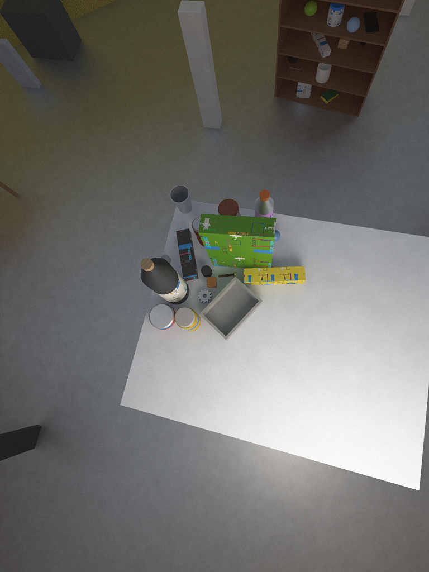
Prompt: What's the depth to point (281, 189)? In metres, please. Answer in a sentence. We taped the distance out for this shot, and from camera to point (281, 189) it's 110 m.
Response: That 110 m doesn't fit this picture. I'd estimate 2.165 m.

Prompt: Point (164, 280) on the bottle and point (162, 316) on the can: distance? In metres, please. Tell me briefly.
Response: Around 0.227 m.

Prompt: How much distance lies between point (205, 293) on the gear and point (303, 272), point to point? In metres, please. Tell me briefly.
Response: About 0.323 m.

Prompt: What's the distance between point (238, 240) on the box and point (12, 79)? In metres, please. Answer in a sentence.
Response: They're about 3.055 m apart.

